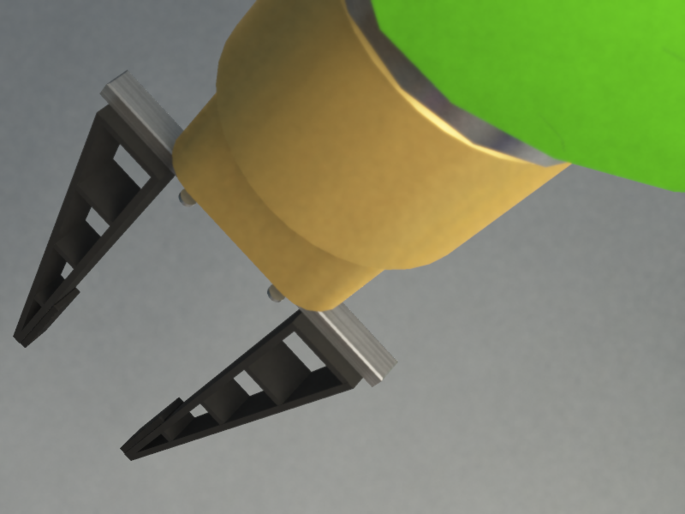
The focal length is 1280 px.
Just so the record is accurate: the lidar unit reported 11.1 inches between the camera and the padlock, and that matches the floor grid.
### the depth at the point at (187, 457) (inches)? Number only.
22.1

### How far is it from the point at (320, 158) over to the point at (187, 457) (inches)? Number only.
12.8

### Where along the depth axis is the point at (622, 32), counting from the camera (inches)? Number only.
7.6

